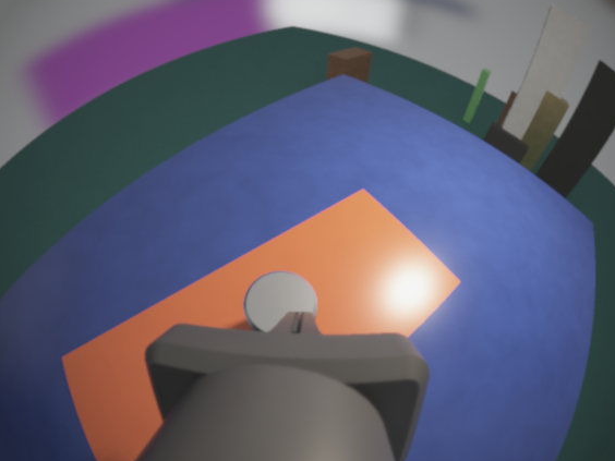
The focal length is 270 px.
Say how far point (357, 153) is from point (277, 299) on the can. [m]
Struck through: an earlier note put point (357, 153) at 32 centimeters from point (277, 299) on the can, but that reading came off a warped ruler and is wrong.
0.415 m

